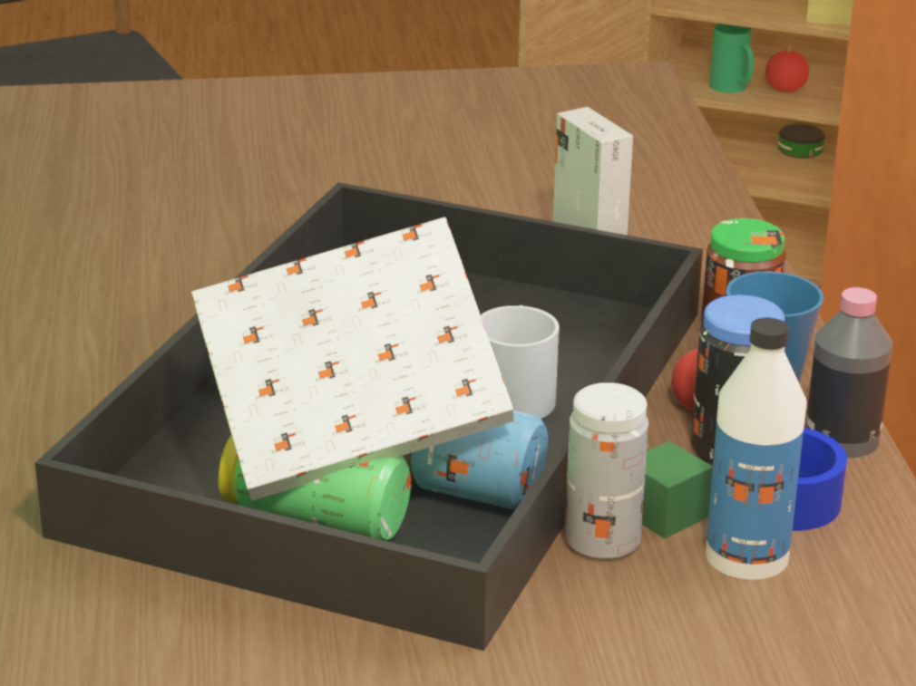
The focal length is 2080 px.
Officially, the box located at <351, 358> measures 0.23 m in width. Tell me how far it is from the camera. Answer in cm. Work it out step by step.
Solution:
Physical size ≈ 23.0 cm (your figure)
Edge pixels: (221, 396), (480, 318)
Size in the image = √((480 − 221)² + (396 − 318)²) = 270 px
Depth = focal length × physical size / size in the image = 2080 × 23.0 / 270 = 177.2 cm
